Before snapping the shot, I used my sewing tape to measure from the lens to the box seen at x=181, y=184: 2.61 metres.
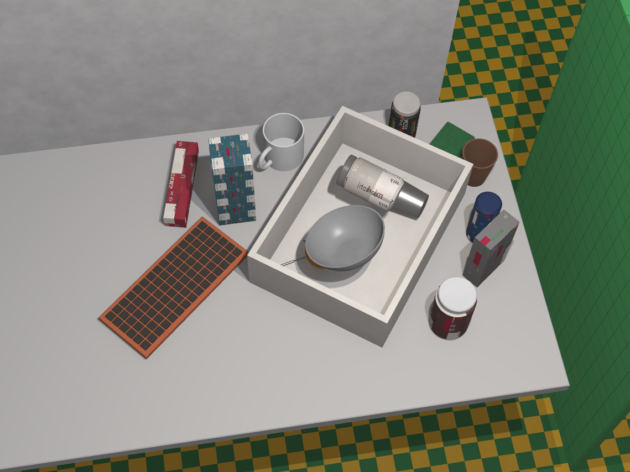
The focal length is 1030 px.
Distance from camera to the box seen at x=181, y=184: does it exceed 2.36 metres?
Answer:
yes
